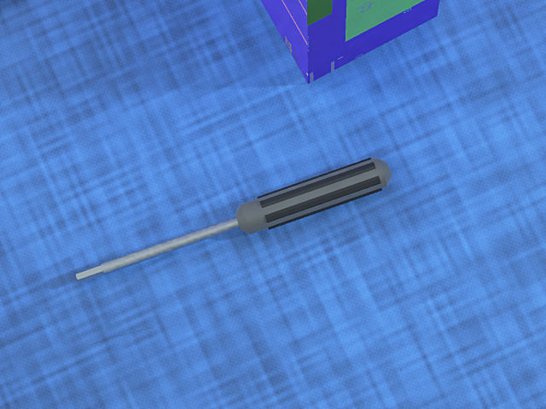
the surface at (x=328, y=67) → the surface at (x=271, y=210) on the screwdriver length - 60 mm
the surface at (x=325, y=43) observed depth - 886 mm
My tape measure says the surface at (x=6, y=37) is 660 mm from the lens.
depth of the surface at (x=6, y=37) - 660 mm
